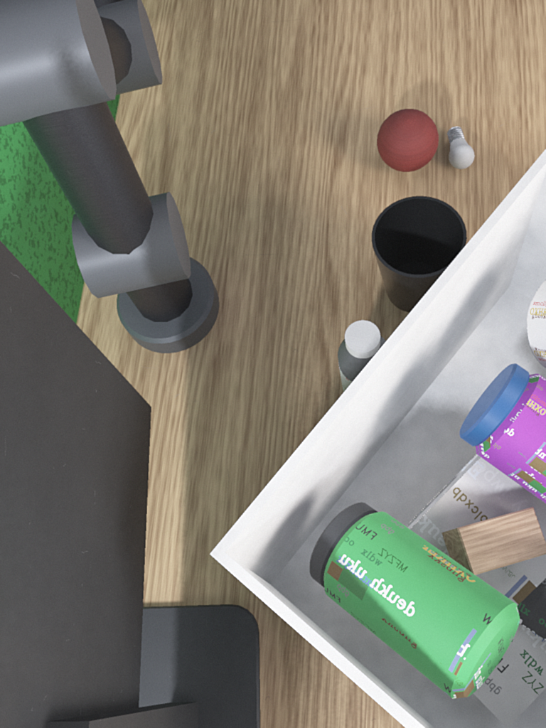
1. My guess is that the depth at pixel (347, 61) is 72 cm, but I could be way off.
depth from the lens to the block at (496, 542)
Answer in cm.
58 cm
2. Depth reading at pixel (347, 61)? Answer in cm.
93 cm
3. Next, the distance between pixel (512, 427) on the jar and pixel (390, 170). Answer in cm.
41 cm
